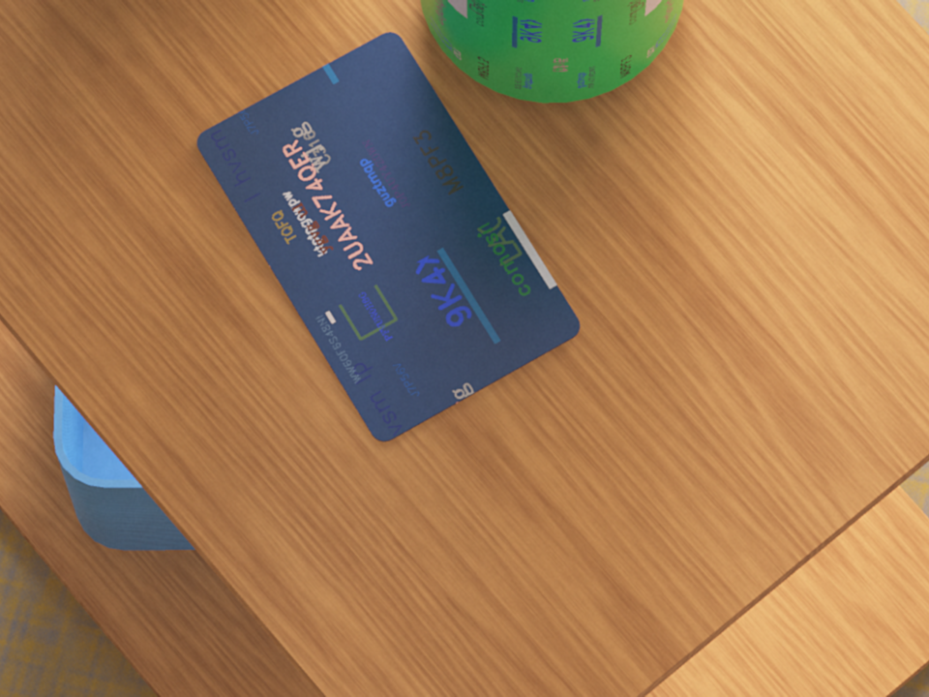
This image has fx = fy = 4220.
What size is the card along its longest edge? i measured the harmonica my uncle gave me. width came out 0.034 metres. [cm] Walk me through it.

Distance from the camera: about 96.3 cm
Endpoints: (295, 82), (482, 388)
Apparent span = sqrt((482 - 295)^2 + (388 - 82)^2) = 359 px
Actual span = distance from the camera * apparent span / focal length = 96.3 * 359 / 4220 = 8.2 cm
